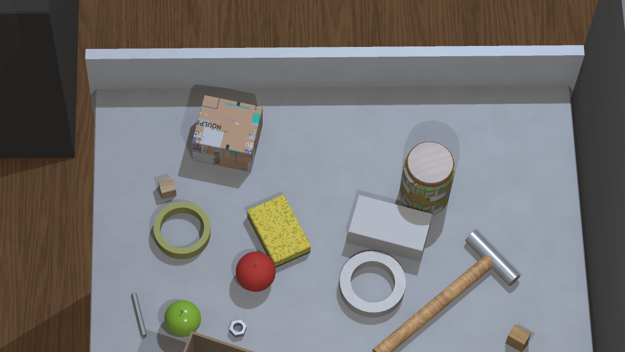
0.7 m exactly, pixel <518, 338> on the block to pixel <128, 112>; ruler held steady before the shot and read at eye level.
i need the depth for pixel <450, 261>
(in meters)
3.03 m
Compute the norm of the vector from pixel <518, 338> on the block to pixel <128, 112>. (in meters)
0.7 m
